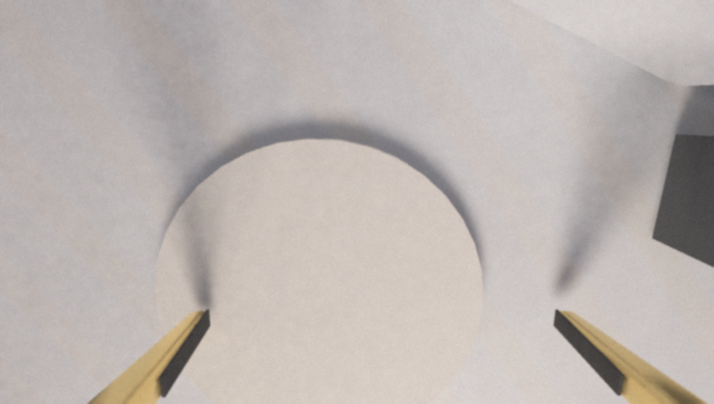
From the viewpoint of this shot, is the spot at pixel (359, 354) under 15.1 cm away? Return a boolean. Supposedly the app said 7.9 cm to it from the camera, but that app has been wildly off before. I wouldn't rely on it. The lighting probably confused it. true
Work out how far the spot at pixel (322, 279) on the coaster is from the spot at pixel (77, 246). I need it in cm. 7.5 cm
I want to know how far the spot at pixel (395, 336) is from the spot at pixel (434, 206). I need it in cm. 4.3 cm
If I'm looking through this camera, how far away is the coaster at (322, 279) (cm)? 12.5 cm
